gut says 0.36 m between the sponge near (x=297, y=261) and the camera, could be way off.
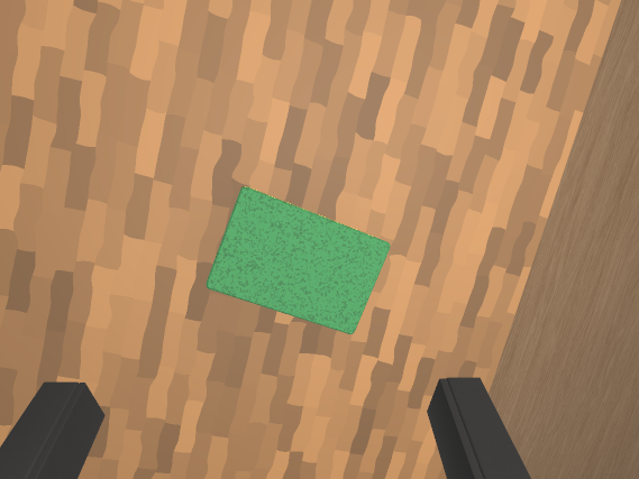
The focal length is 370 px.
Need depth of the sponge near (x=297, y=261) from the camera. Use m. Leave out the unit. 0.211
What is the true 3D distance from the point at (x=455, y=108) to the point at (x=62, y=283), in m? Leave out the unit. 0.282
